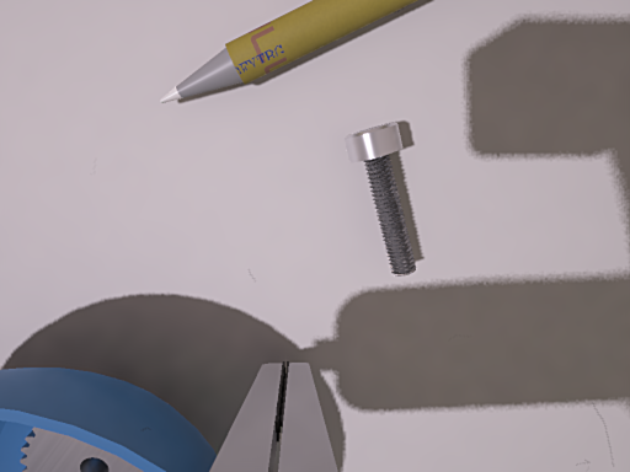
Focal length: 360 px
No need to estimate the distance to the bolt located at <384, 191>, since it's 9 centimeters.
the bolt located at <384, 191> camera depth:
9 centimeters
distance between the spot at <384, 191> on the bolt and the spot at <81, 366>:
10 centimeters
